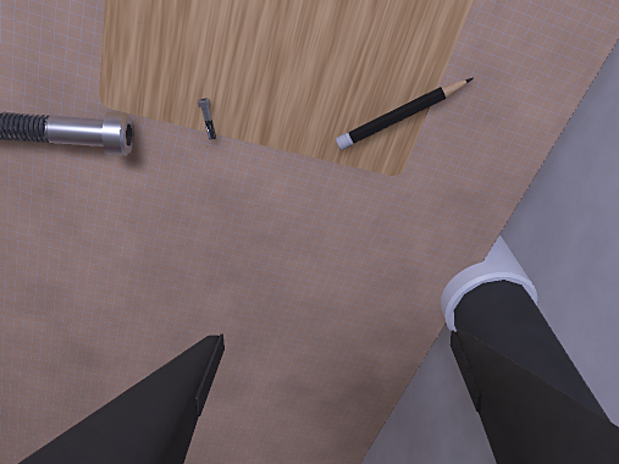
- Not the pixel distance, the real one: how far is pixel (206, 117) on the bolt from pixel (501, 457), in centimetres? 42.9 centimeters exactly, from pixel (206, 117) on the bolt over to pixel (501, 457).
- 42.9 centimeters
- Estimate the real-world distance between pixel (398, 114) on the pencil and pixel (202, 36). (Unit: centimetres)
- It comes to 20.1 centimeters.
